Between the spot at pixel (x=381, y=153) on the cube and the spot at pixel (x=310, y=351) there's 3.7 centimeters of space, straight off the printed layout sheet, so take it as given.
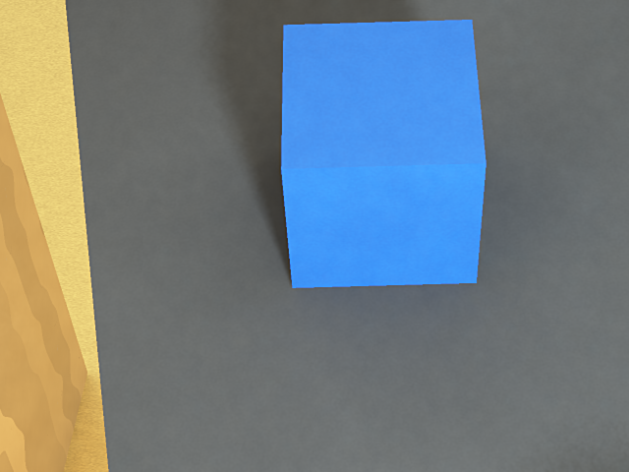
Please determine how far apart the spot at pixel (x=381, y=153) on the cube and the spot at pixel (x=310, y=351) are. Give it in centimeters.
3.7 centimetres

